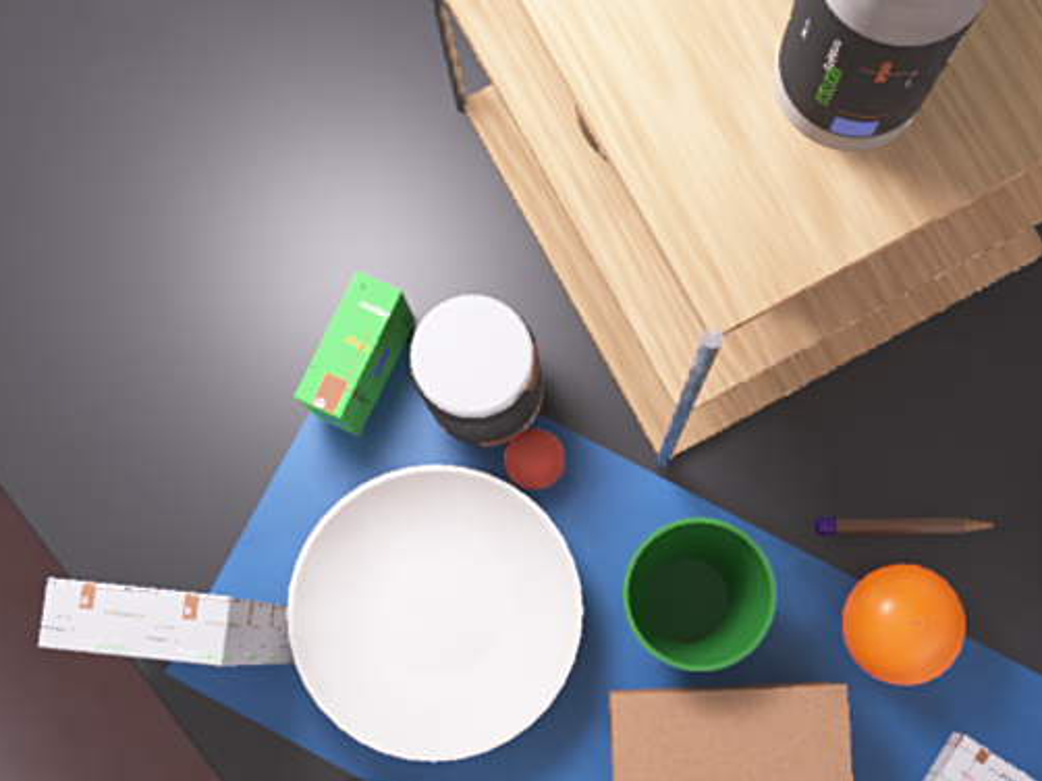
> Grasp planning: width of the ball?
Maybe 37 mm.
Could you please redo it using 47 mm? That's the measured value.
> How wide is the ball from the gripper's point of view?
47 mm wide.
